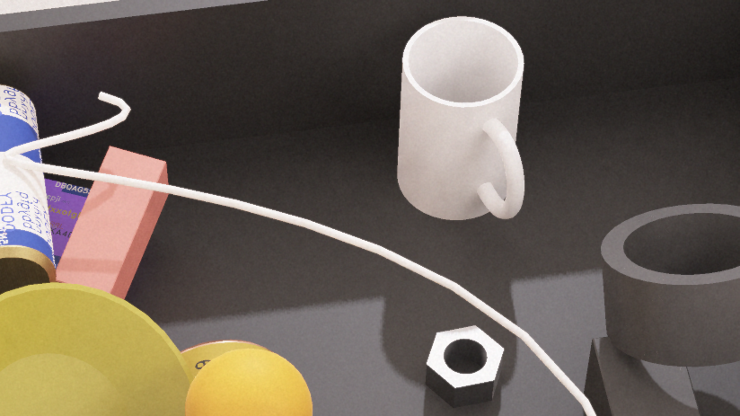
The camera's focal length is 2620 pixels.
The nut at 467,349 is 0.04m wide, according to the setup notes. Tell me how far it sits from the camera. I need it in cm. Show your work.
Real size ≈ 4.0 cm (from the question)
Endpoints: (429, 355), (498, 378)
Apparent size = √((498 − 429)² + (378 − 355)²) = 73 px
Distance from the camera = focal length × real size ÷ apparent size = 2620 × 4.0 ÷ 73 = 143.6 cm
